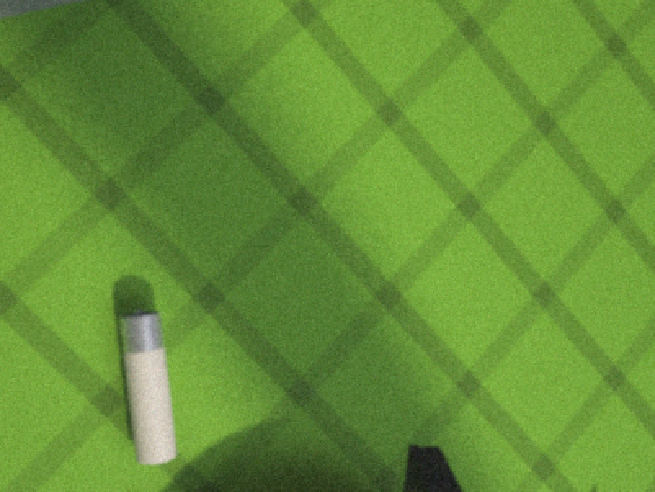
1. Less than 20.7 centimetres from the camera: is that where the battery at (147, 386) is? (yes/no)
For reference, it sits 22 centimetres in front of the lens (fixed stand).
no
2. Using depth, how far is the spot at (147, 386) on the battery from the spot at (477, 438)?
15.6 centimetres
